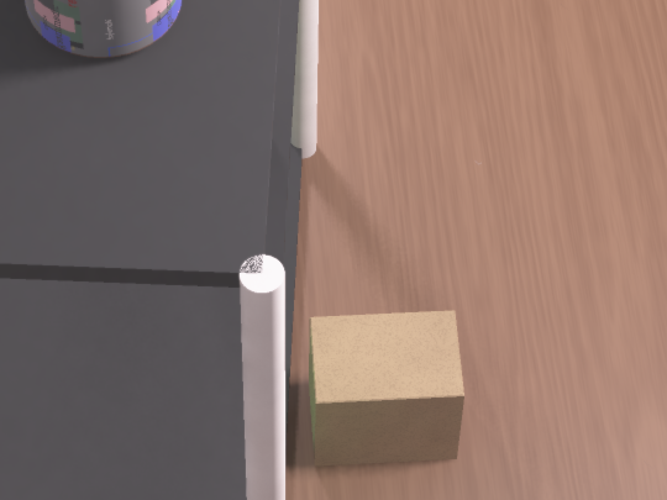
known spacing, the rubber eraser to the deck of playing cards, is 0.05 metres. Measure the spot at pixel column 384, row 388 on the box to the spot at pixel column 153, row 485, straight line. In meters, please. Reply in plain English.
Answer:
0.28 metres or so.
